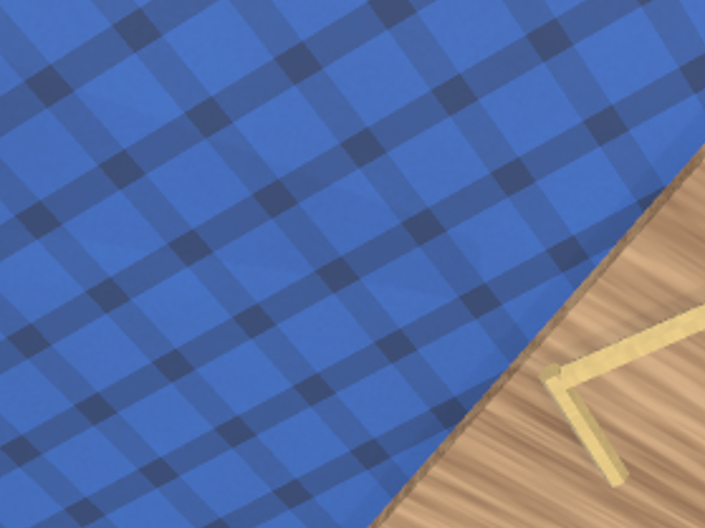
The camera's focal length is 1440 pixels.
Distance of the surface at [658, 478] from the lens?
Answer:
18.3 cm
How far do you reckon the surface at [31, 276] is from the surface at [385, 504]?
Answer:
5.4 cm
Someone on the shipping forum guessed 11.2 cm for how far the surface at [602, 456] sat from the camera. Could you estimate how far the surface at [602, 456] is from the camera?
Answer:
17.8 cm
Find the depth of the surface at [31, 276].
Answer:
17.6 cm
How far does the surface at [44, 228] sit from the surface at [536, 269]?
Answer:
5.8 cm
